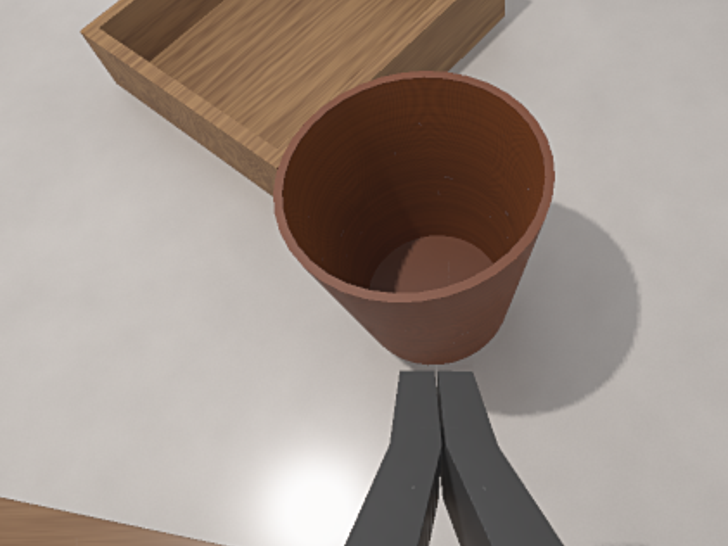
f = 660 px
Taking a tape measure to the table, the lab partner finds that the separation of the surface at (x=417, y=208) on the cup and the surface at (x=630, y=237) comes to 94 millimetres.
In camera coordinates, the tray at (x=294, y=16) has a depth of 389 millimetres.
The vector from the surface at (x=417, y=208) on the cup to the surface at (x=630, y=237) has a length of 94 millimetres.
